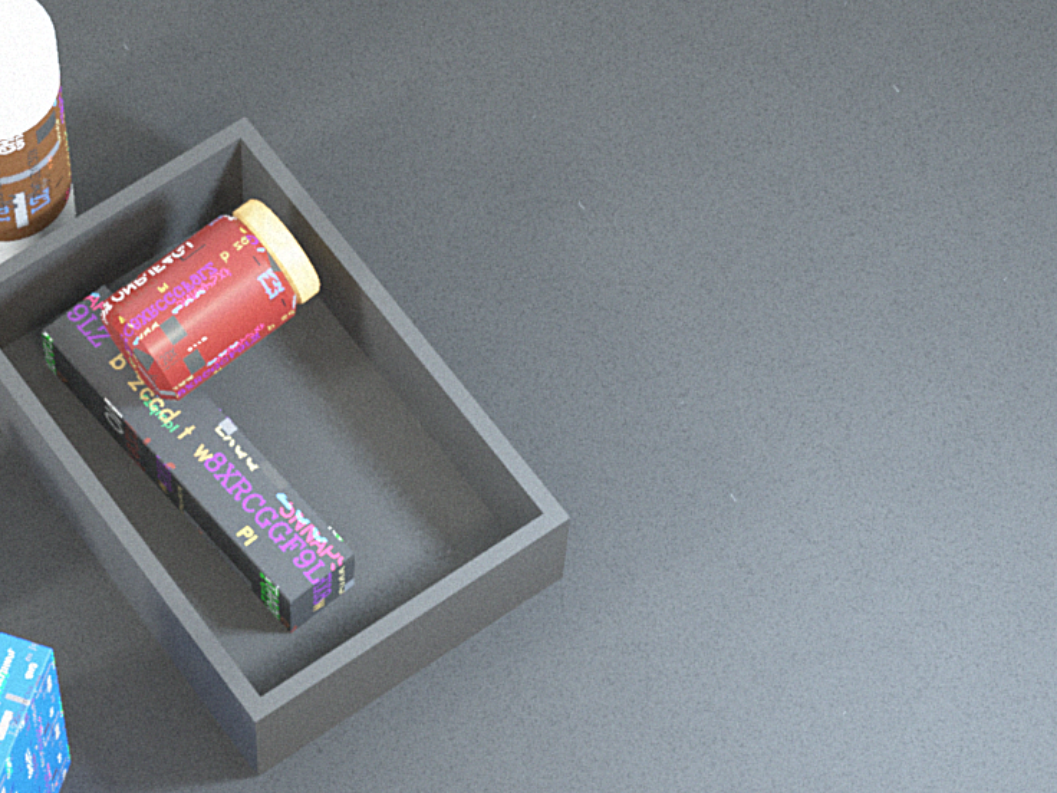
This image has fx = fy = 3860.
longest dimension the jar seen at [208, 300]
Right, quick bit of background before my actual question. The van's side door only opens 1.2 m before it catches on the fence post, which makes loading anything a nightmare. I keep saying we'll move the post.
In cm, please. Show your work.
Depth ≈ 204.8 cm
Opposite edges: (128, 360), (294, 238)
Size in pixels = √((294 - 128)² + (360 - 238)²) = 206 px
Physical size = depth · size in pixels / focal length = 204.8 · 206 / 3860 = 10.9 cm
